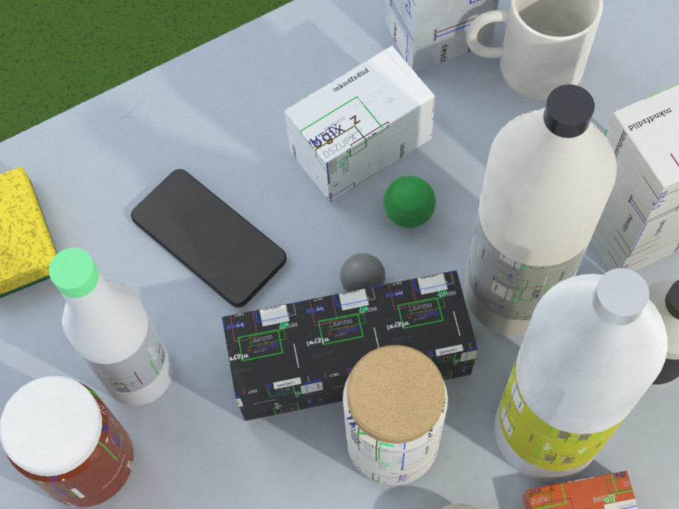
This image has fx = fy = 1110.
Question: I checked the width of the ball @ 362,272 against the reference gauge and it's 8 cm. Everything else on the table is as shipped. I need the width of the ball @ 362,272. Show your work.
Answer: True span: about 8.0 cm (as stated)
Answer: 8.0 cm
